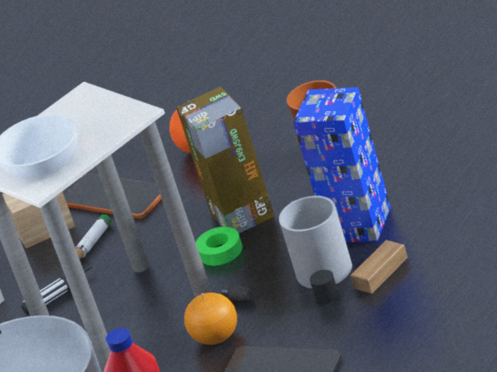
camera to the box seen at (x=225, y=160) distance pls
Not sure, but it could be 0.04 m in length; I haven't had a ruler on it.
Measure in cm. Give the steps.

Actual size ≈ 19.7 cm
Edges: (204, 94), (248, 228)
Size in pixels = √((248 − 204)² + (228 − 94)²) = 141 px
Focal length ≈ 2270 px
Distance = focal length × actual size ÷ size in pixels = 2270 × 19.7 ÷ 141 = 317.2 cm
